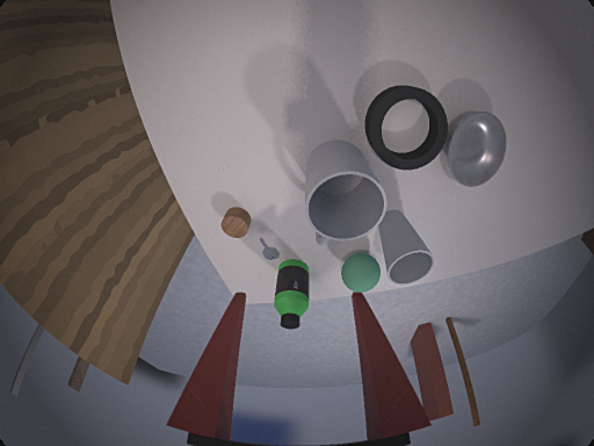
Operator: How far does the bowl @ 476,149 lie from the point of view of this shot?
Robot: 24.9 cm
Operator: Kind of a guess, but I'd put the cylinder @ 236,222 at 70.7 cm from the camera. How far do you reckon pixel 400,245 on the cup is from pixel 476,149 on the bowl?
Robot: 19.1 cm
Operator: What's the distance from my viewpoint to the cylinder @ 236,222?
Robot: 32.2 cm
